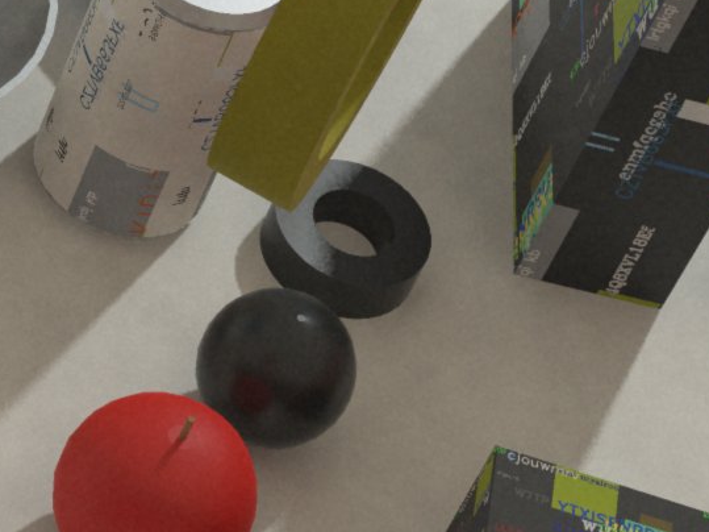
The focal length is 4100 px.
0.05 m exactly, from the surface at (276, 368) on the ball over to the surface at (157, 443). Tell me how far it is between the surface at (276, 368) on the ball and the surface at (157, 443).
Measured in 3D, the distance from the surface at (276, 368) on the ball to the surface at (157, 443) is 0.05 m.
